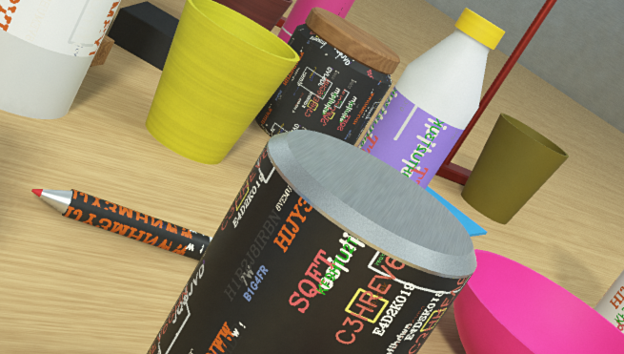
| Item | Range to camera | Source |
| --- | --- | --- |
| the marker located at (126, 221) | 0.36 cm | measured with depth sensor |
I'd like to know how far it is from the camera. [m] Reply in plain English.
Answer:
It looks closer to 0.36 metres, so I'd double-check that 0.36 cm.
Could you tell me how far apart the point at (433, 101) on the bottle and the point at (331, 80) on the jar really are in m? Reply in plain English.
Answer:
Straight line: 0.124 metres.
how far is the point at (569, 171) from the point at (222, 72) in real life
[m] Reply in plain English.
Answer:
1.079 metres or so.
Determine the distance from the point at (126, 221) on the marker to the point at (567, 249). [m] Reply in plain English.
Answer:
0.603 metres or so.
